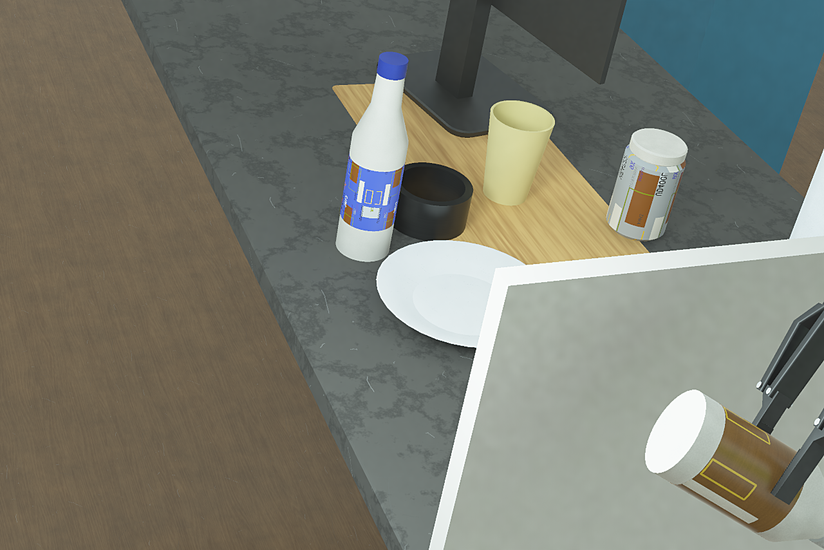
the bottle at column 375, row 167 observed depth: 1.39 m.
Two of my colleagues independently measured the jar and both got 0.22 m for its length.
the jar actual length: 0.22 m.
